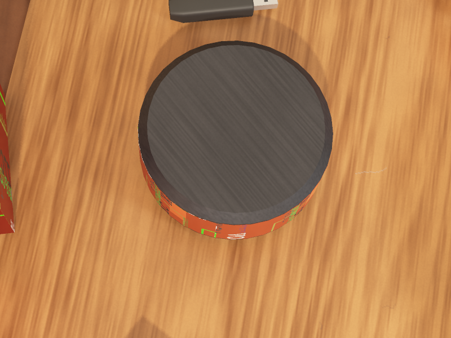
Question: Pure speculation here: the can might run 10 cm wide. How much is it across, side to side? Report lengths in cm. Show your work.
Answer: Depth ≈ 43.3 cm
Endpoints: (144, 96), (319, 181)
Apparent size = √((319 - 144)² + (181 - 96)²) = 195 px
Focal length ≈ 1000 px
Actual size = depth · apparent size / focal length = 43.3 · 195 / 1000 = 8.4 cm
